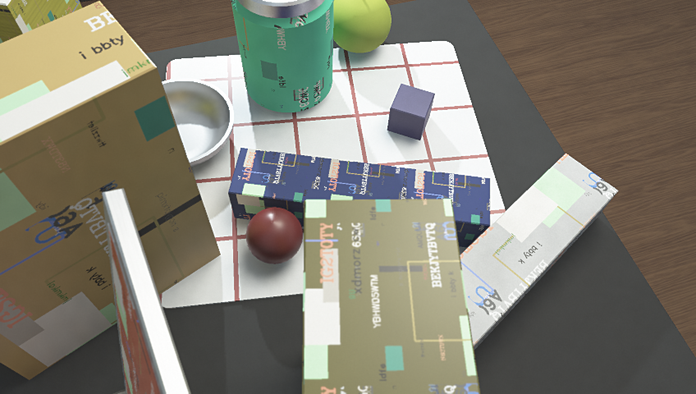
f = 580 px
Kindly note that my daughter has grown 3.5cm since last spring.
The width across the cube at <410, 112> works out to 3cm.
